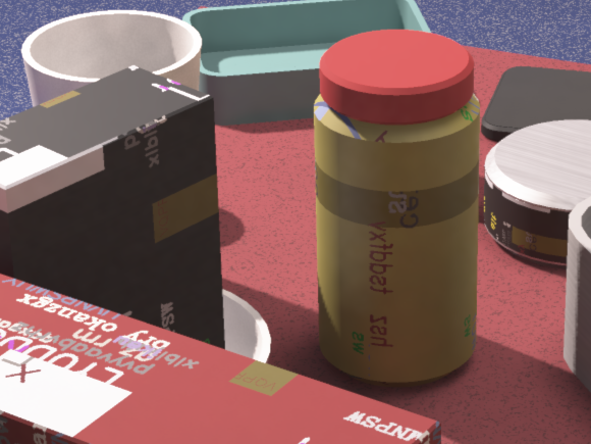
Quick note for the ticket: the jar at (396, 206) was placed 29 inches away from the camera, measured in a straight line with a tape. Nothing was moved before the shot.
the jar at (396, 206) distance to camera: 29 inches
